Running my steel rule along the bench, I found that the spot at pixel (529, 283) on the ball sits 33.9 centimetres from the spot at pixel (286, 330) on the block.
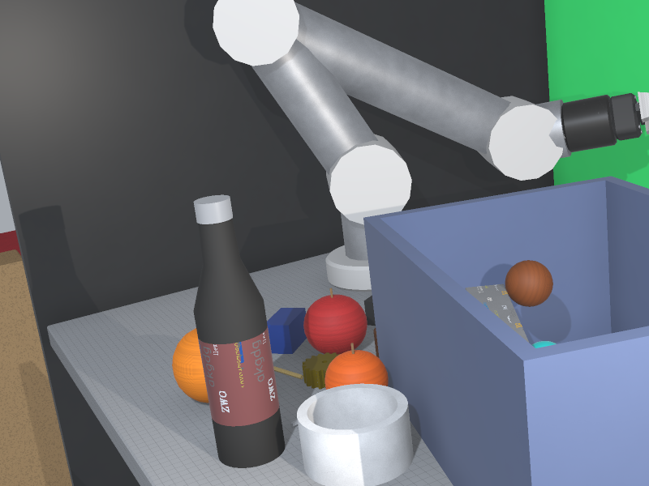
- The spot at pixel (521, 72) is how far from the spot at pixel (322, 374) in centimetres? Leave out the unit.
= 87.2
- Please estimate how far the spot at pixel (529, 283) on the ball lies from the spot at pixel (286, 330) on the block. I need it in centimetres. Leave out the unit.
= 33.9
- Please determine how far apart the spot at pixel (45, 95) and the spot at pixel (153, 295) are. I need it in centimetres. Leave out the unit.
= 34.6
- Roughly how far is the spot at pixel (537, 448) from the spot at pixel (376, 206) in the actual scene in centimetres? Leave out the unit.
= 73.1
